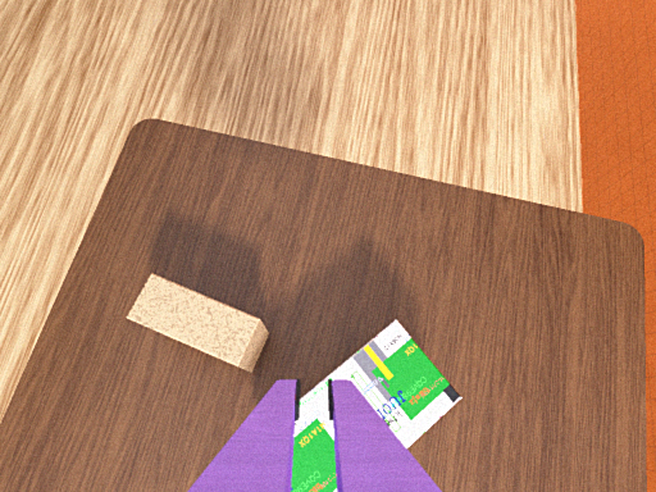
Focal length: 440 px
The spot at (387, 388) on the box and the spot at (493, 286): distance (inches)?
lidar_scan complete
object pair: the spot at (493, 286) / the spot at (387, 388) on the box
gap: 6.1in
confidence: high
6.1
